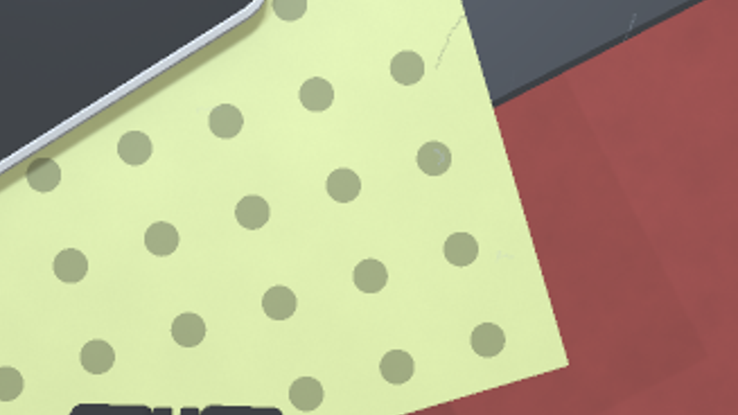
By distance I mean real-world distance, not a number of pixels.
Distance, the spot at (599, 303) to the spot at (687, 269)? around 11.3 cm
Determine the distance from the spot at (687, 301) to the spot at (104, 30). around 105.2 cm
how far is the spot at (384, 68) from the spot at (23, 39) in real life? around 9.1 cm
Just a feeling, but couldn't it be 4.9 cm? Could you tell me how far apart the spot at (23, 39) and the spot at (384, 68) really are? around 9.1 cm
